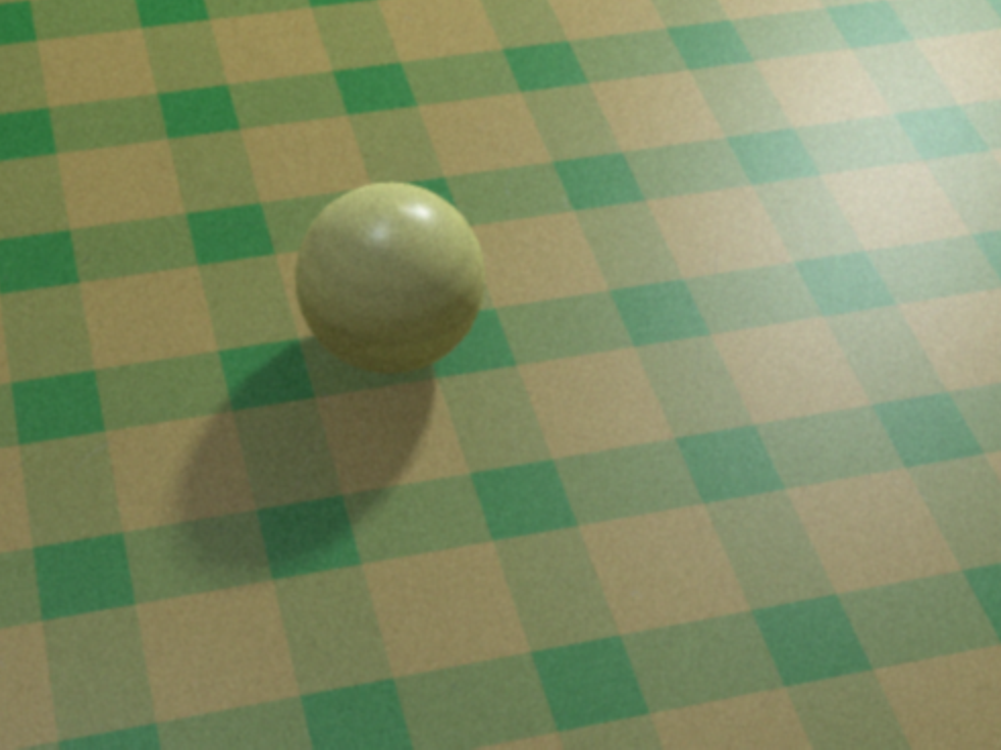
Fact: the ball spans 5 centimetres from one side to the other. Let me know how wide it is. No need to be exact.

The true width of the ball is 5 centimetres.

